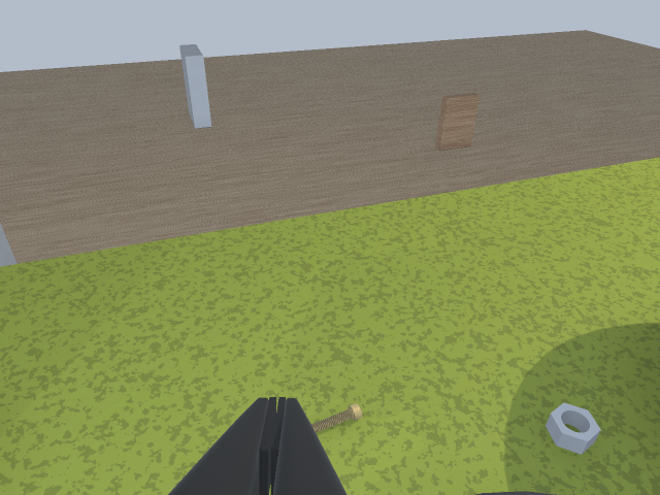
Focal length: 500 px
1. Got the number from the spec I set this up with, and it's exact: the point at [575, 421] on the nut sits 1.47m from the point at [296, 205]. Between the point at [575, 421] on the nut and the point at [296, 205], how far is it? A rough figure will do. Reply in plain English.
From the point at [575, 421] on the nut to the point at [296, 205] it is 1.47m.
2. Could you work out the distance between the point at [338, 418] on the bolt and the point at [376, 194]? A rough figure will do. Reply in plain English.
As the crow flies, the point at [338, 418] on the bolt to the point at [376, 194] is 1.55m.
